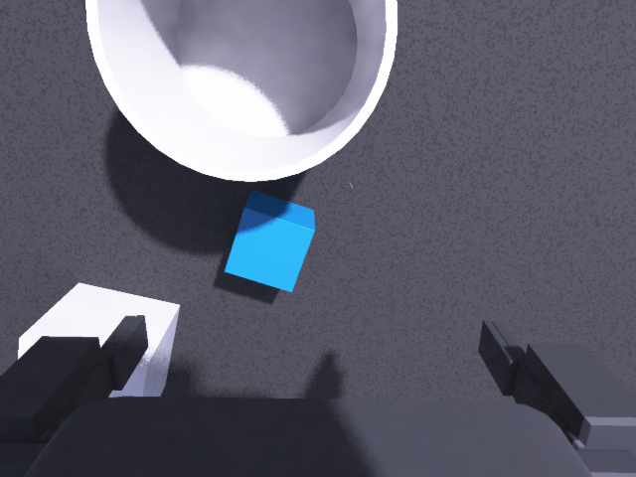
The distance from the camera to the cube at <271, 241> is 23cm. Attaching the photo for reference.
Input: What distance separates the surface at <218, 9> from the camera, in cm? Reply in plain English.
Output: The depth of the surface at <218, 9> is 22.2cm.
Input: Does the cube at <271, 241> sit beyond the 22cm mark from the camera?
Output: Yes
